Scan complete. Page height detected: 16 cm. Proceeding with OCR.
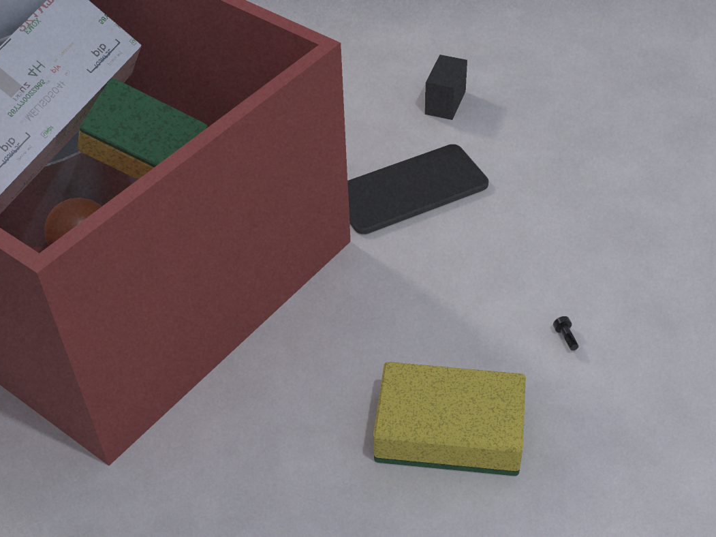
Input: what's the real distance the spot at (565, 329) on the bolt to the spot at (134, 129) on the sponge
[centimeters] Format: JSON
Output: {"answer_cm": 38.9}
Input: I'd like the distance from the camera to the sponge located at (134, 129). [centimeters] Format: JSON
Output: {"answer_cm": 84.7}
